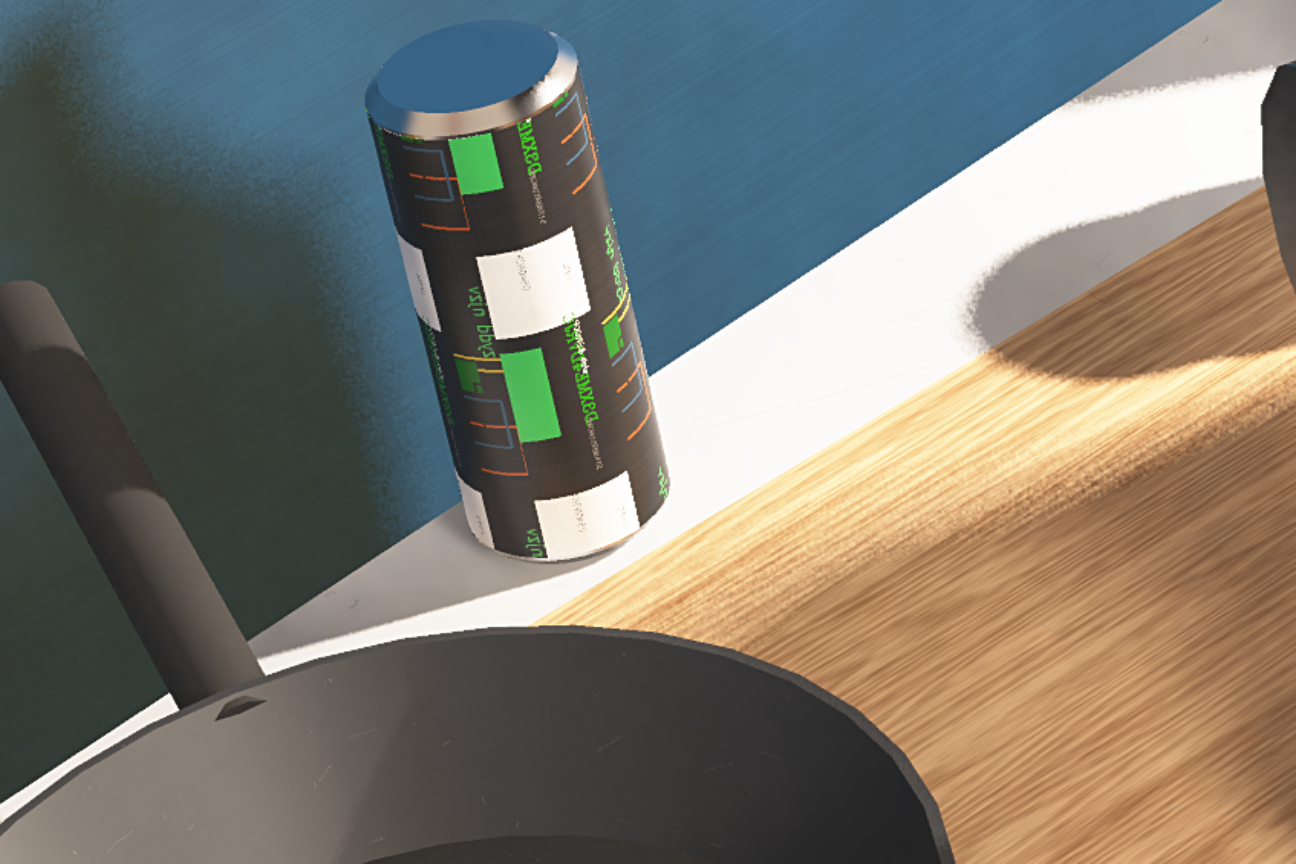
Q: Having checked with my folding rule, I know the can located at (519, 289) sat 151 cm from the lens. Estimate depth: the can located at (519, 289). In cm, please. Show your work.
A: Distance from the camera ≈ 151.0 cm (as stated)
There's nothing to calculate: the depth is 151.0 cm.
